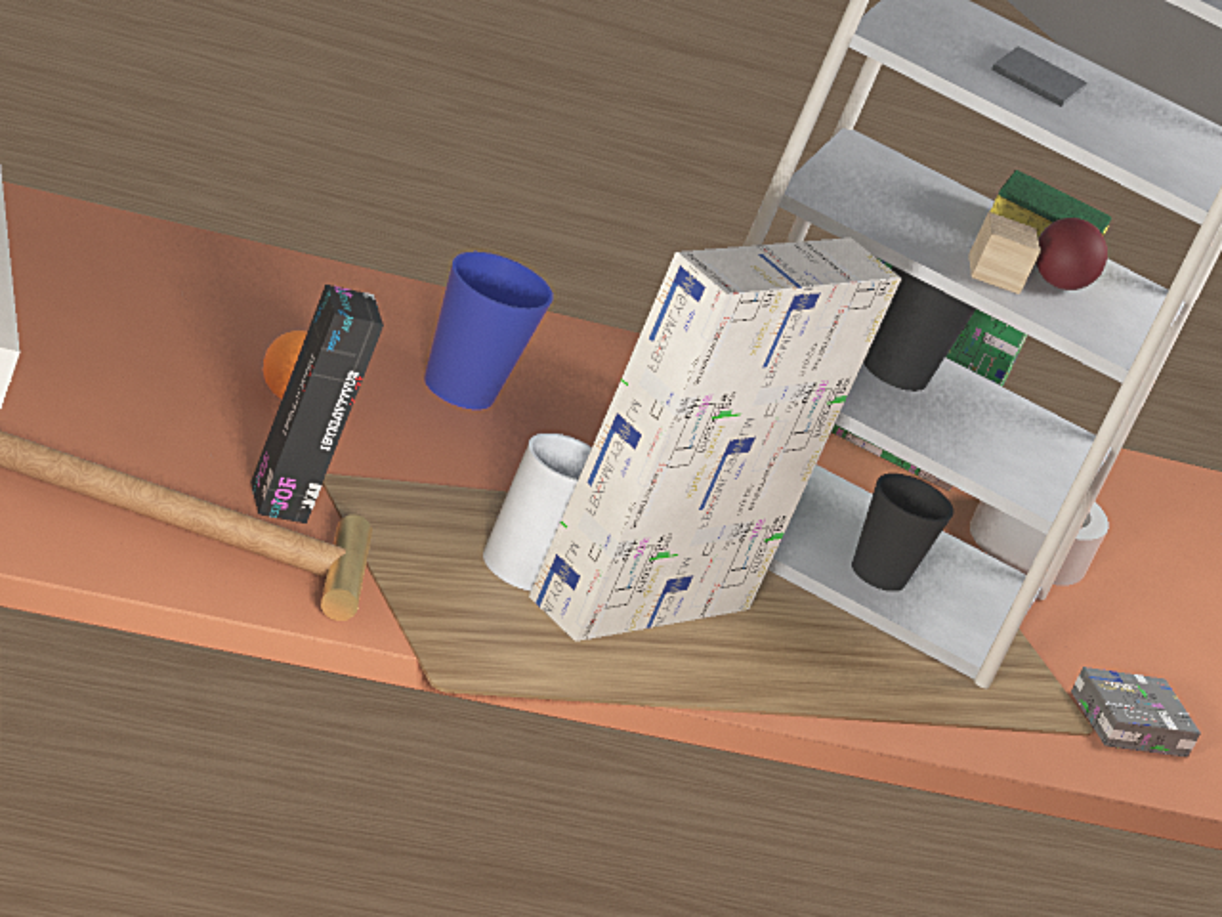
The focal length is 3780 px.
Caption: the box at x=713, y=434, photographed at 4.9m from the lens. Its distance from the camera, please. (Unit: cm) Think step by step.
Distance from the camera ≈ 490.0 cm (your figure)
No estimate is needed, so the answer is 490.0 cm.
